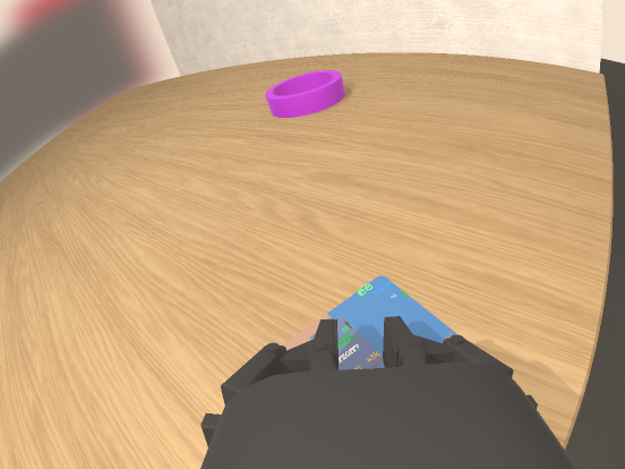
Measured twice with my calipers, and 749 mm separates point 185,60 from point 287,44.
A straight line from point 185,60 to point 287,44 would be 749 mm long.
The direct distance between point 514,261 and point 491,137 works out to 148 mm.
